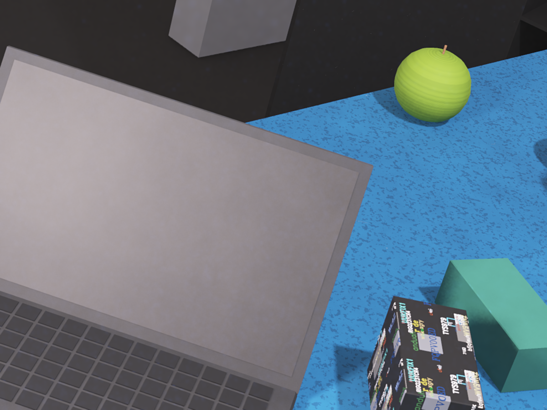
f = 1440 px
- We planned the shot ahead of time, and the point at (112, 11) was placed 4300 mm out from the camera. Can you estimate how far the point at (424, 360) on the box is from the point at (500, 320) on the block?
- 173 mm.
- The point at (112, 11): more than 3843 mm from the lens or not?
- Yes.
